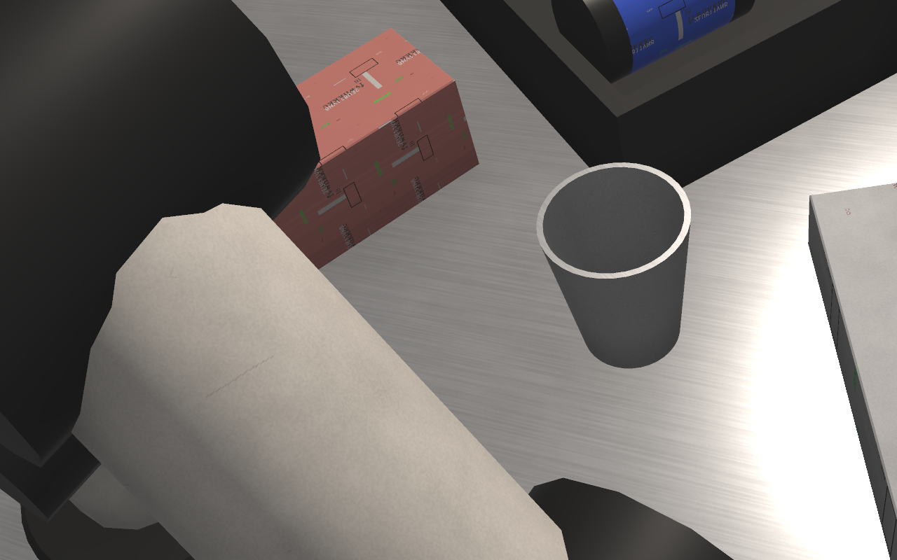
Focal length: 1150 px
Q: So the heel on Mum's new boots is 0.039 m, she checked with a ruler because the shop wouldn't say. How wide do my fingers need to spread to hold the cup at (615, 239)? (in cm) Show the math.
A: Distance ≈ 52.0 cm
Edge pixels: (546, 257), (685, 271)
Apparent span = √((685 - 546)² + (271 - 257)²) = 140 px
Physical span = distance · apparent span / focal length = 52.0 · 140 / 1150 = 6.3 cm
